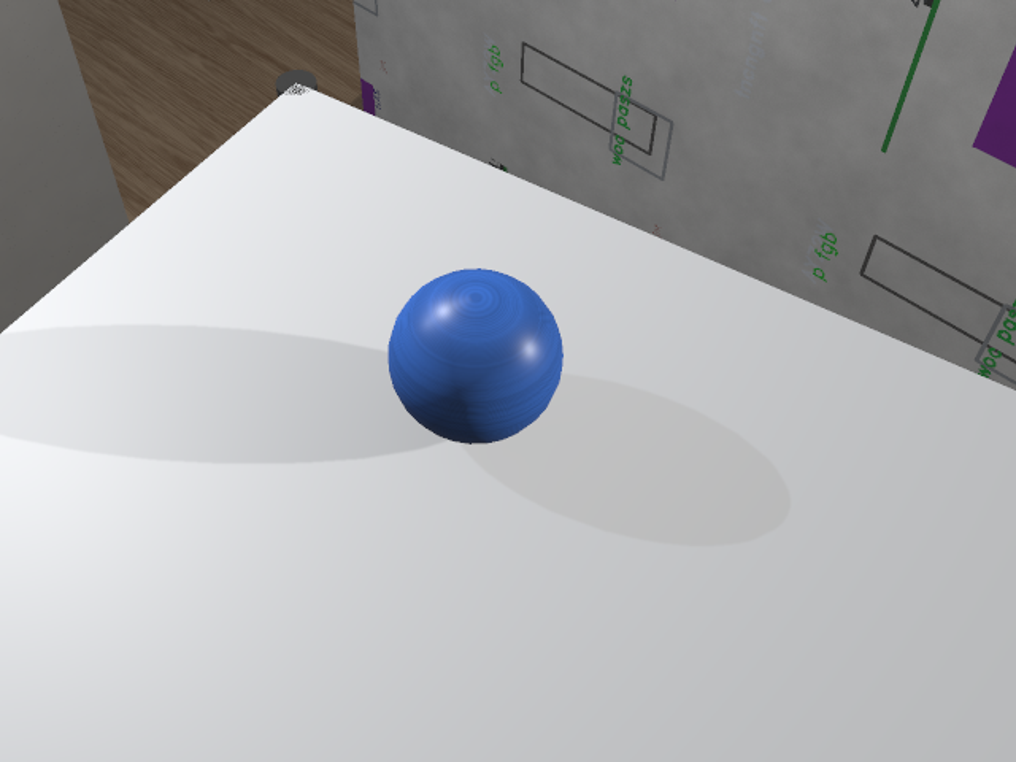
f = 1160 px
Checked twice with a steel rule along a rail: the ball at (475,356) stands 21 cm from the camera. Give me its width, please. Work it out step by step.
Distance = 21.0 cm (as stated)
Endpoints: (397, 317), (552, 394)
Size in the image = √((552 − 397)² + (394 − 317)²) = 173 px
Real size = distance × size in the image / focal length = 21.0 × 173 / 1160 = 3.1 cm
